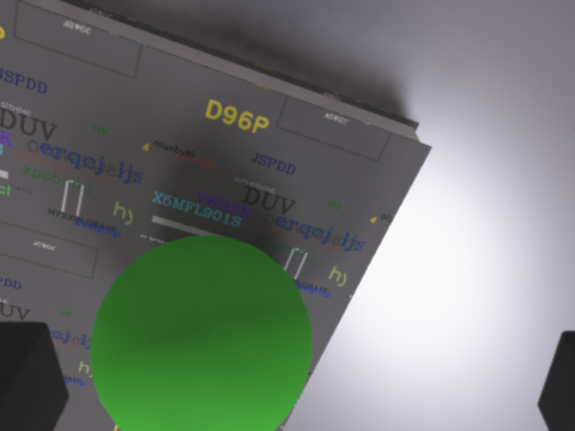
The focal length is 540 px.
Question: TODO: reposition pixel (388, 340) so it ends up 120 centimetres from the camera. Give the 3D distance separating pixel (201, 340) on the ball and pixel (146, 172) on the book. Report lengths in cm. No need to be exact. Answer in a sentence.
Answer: It's about 6 centimetres.

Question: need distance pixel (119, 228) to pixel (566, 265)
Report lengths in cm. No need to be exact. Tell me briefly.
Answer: Roughly 18 centimetres.

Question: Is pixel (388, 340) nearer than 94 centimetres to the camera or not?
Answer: yep

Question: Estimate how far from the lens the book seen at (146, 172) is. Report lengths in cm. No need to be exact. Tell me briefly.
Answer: Approximately 18 centimetres.

